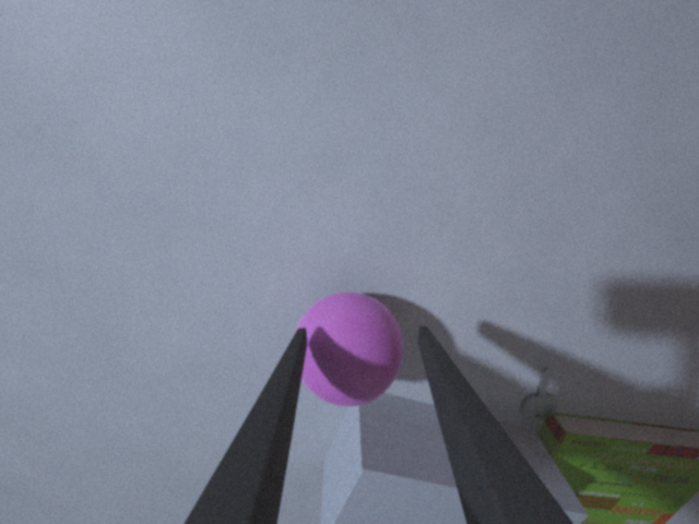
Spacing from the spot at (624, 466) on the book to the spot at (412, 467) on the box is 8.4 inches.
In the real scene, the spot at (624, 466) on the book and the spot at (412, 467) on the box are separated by 8.4 inches, point to point.
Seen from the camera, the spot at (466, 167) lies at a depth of 7.1 inches.
